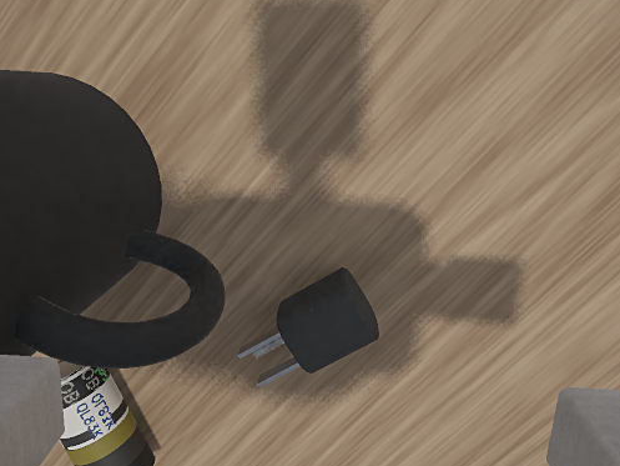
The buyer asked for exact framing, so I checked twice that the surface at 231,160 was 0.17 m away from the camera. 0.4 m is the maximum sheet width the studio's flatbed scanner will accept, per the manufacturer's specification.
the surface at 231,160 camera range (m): 0.17
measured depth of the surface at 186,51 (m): 0.16
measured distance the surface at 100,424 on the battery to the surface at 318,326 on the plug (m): 0.08
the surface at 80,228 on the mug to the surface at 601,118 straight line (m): 0.15
